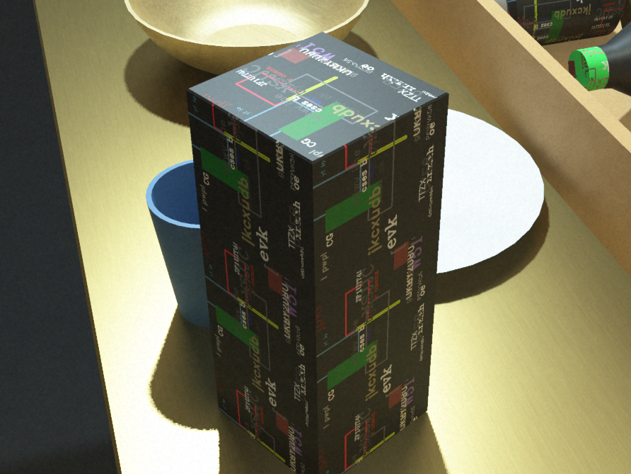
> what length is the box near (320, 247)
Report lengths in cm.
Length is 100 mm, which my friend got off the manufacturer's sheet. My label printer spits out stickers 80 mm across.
10 centimeters
